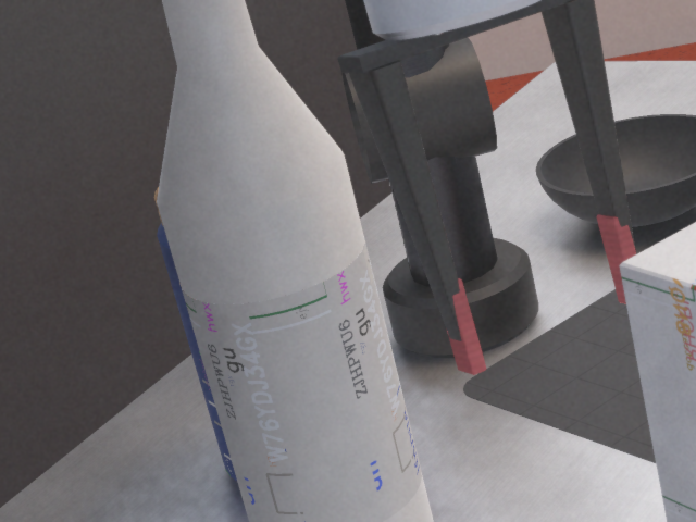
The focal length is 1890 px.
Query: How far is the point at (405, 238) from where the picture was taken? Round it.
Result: 98 cm
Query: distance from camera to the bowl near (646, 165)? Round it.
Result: 113 cm
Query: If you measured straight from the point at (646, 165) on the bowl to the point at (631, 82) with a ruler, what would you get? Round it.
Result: 18 cm
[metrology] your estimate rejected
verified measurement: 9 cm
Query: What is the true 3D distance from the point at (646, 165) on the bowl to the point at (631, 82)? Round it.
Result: 9 cm
